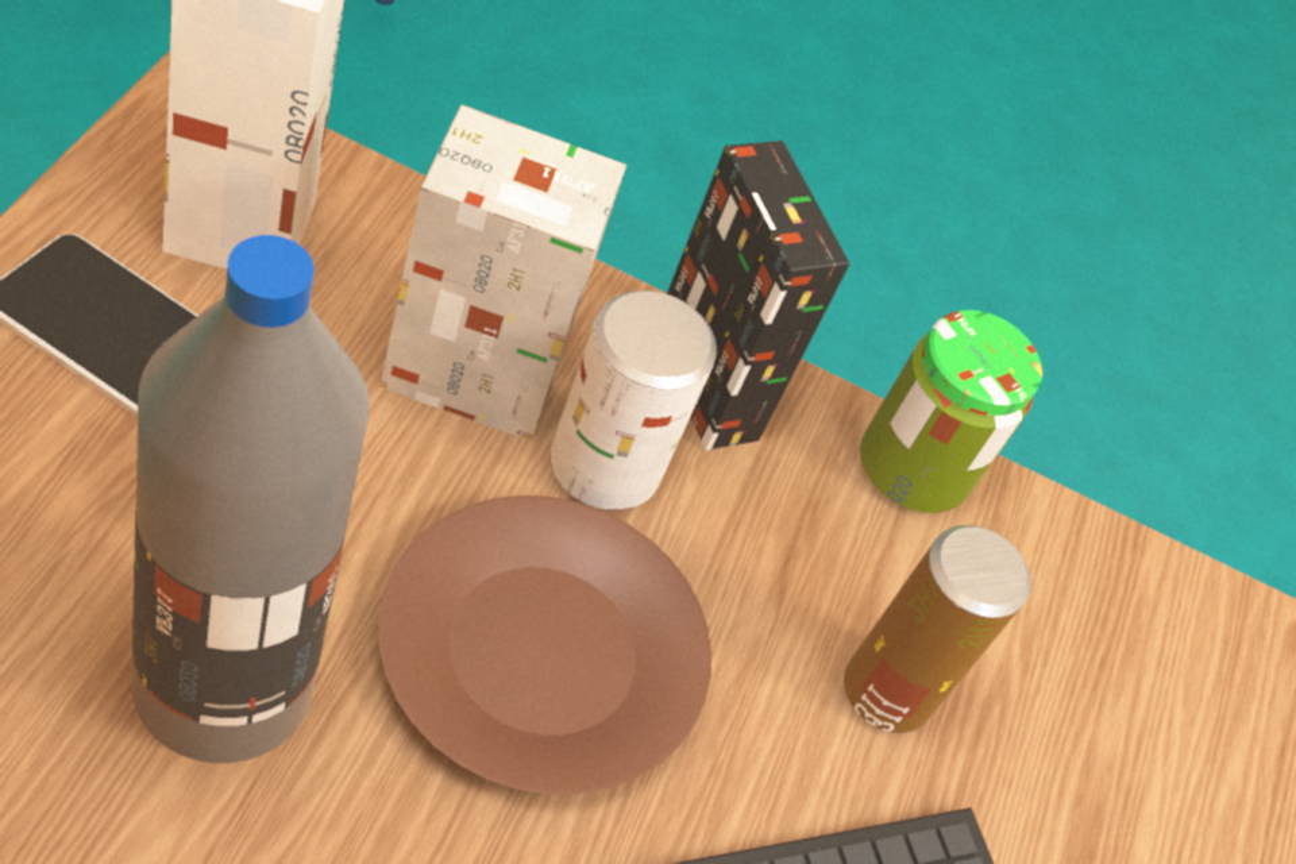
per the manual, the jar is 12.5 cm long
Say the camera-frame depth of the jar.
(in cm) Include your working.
Real size = 12.5 cm (from the question)
Edge pixels: (897, 503), (1006, 321)
Apparent size = √((1006 - 897)² + (503 - 321)²) = 212 px
Focal length ≈ 1680 px
Distance from the camera = focal length × real size / apparent size = 1680 × 12.5 / 212 = 99.1 cm
